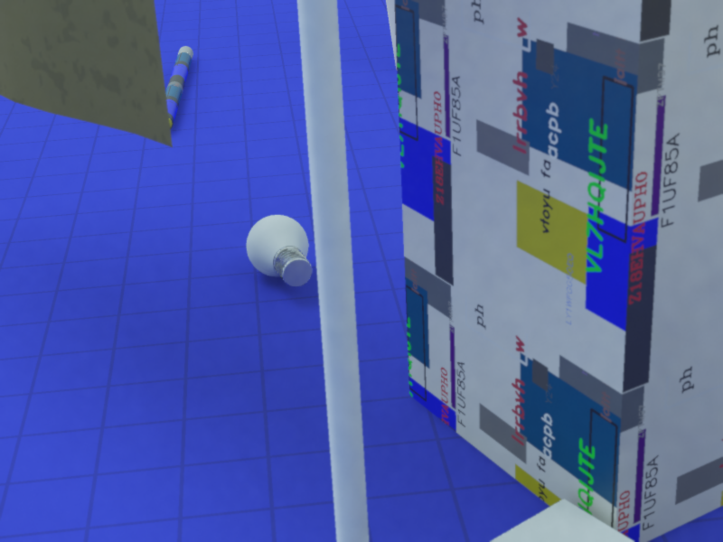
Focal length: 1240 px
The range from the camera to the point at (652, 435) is 12 inches.
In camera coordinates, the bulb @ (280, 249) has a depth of 18 inches.
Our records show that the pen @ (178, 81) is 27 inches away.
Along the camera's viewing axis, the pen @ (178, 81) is 27 inches out.
